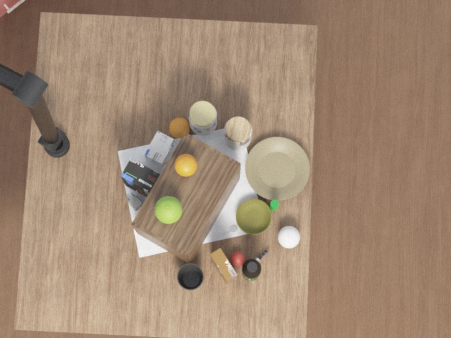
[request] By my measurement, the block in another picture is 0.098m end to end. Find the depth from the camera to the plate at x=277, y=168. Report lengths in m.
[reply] 3.28 m, roughly.
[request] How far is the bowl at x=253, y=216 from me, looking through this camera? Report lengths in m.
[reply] Close to 3.26 m.
